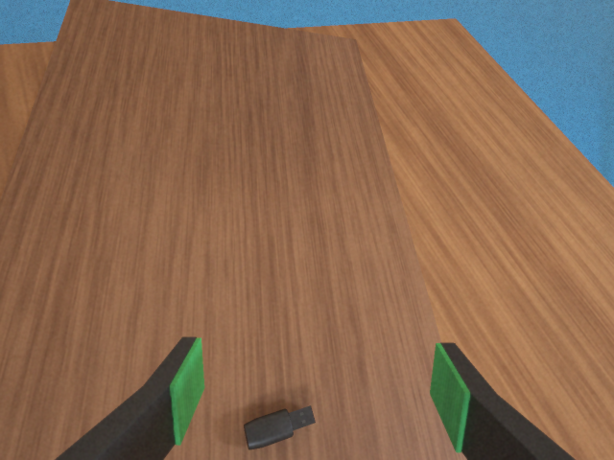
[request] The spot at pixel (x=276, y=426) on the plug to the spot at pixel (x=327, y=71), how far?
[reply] They're about 290mm apart.
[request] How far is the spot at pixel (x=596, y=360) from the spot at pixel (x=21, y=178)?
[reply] Close to 385mm.
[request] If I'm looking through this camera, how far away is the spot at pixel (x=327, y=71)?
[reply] It's roughly 333mm from the lens.
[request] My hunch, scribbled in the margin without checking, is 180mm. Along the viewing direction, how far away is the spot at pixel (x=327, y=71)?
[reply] Its depth is about 333mm.
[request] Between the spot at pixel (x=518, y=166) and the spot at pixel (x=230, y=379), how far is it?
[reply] Around 303mm.
